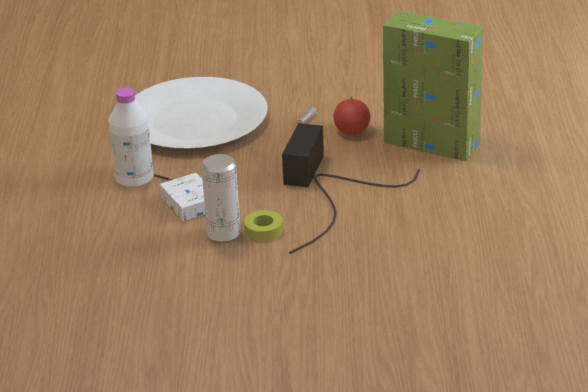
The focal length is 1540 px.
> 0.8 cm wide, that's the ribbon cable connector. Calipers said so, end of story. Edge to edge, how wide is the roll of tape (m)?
0.06 m
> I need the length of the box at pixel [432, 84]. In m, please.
0.23 m
